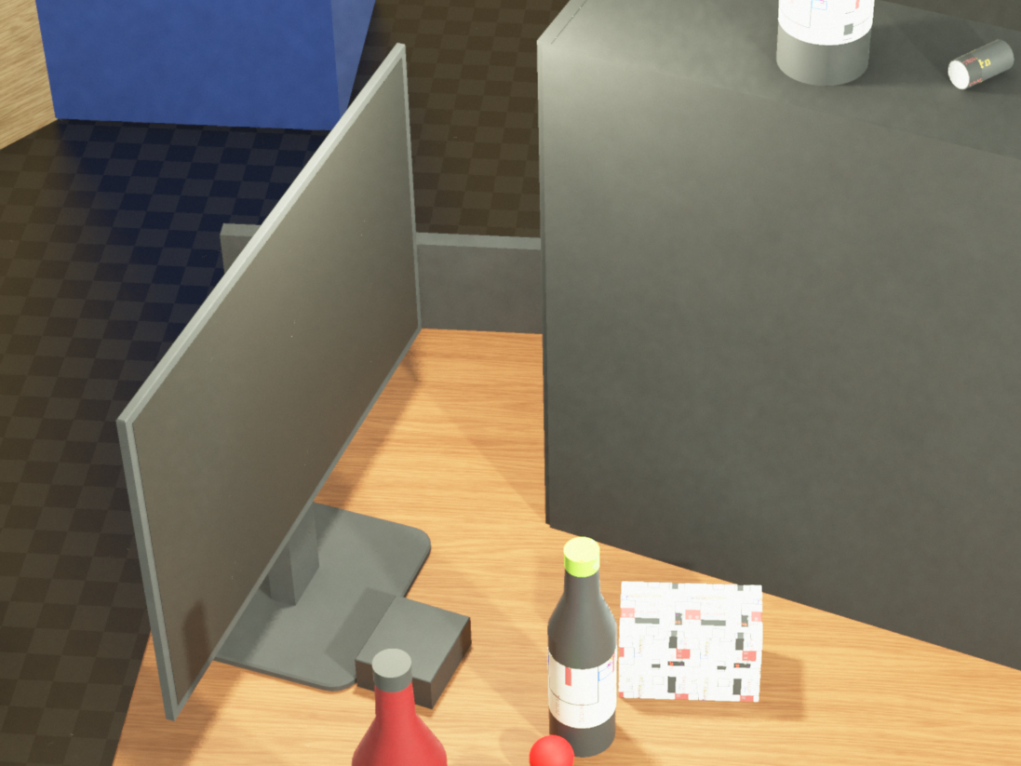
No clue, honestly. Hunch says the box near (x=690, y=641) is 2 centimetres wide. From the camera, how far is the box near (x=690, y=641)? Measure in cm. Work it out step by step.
Physical size ~ 12.6 cm
Edge pixels: (620, 639), (762, 643)
Size in the image = sqrt((762 - 620)**2 + (643 - 639)**2) = 142 px
Focal length ~ 2480 px
Depth = focal length * physical size / size in the image = 2480 * 12.6 / 142 = 220.1 cm
